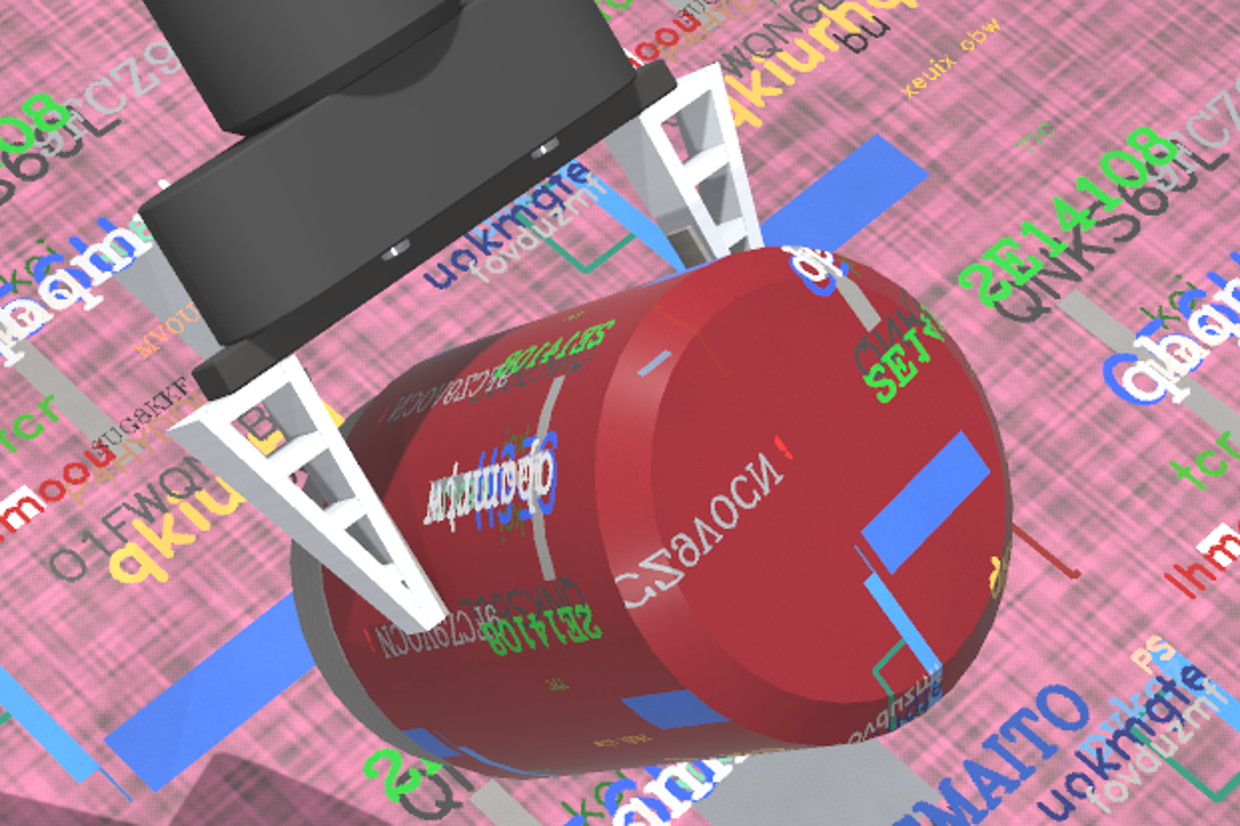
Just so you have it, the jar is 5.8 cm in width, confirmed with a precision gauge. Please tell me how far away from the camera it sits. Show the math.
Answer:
Actual size = 5.8 cm (from the question)
Endpoints: (623, 291), (677, 763)
Size in pixels = √((677 - 623)² + (763 - 291)²) = 475 px
Focal length ≈ 3510 px
Distance from the camera = focal length · actual size / size in pixels = 3510 · 5.8 / 475 = 42.9 cm
